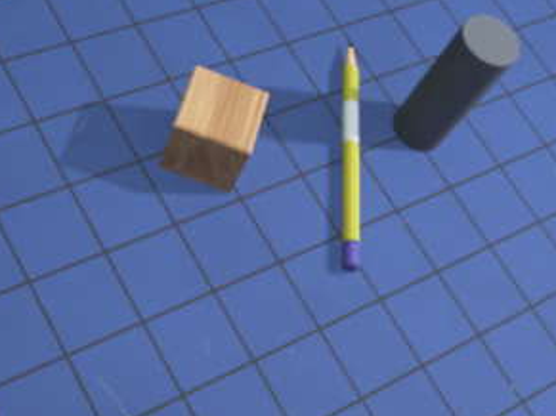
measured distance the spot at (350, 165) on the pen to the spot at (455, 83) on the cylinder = 2.1 in
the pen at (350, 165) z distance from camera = 14.1 in
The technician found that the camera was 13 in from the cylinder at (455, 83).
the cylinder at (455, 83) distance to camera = 13 in
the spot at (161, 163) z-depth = 12.4 in
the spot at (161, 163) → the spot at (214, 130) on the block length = 1.2 in
